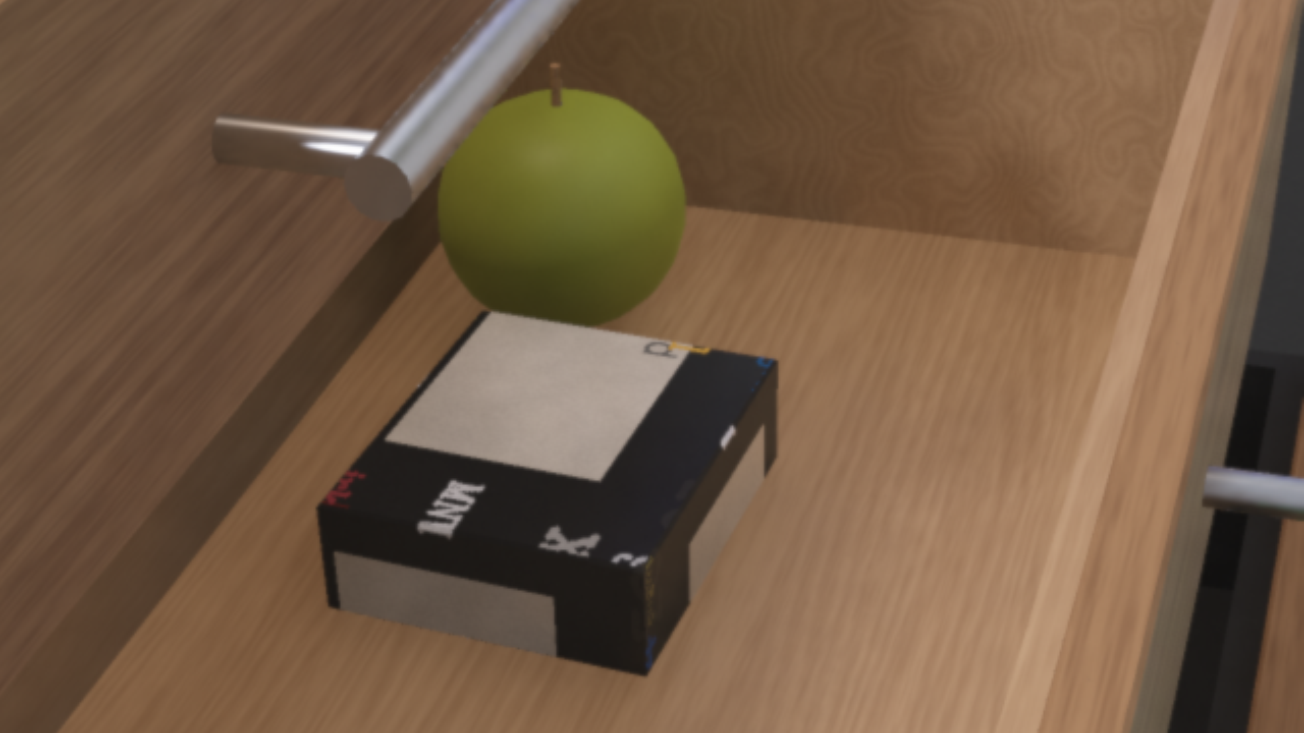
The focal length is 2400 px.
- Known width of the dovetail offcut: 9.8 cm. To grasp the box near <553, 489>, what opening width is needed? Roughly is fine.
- My estimate is 8 cm.
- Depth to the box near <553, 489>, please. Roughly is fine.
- 49 cm from the camera.
